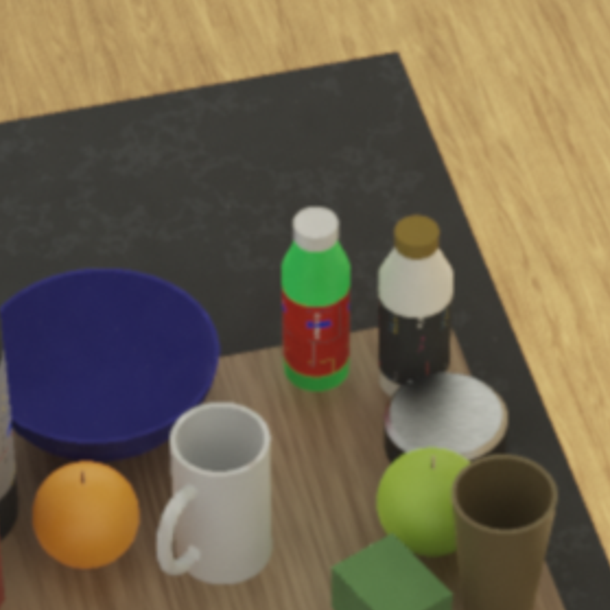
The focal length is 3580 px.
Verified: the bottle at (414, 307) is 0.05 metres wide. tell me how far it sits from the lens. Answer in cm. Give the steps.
Physical span ≈ 5.0 cm, as given
Edge pixels: (379, 306), (451, 306)
Span in the image = 451 - 379 = 72 px
Depth = focal length · physical span / span in the image = 3580 · 5.0 / 72 = 248.6 cm
